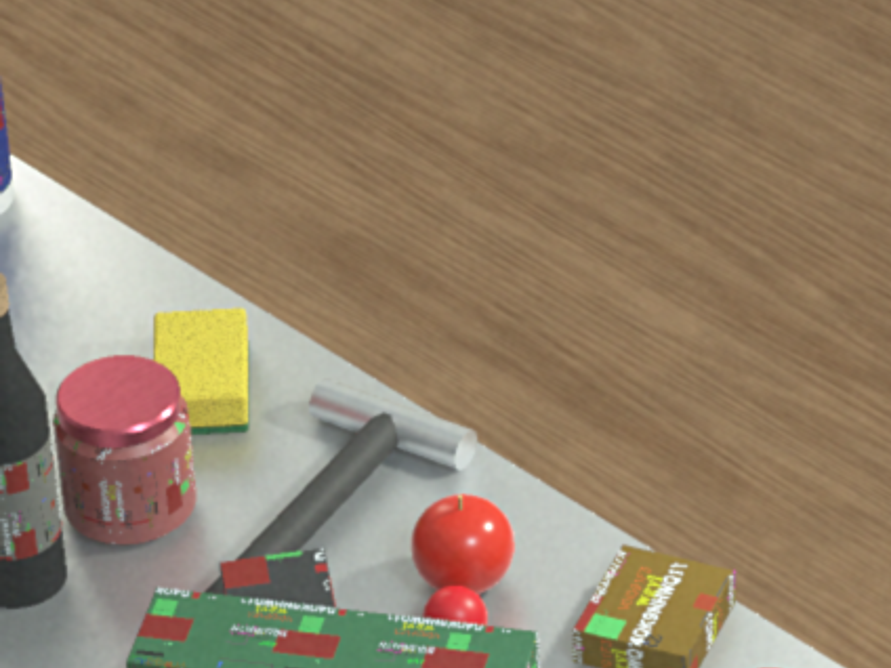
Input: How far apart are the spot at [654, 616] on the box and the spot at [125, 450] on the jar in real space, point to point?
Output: approximately 0.34 m
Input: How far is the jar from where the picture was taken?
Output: approximately 3.06 m
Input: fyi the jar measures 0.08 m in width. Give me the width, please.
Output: 0.08 m
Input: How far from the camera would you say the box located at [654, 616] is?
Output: approximately 2.98 m
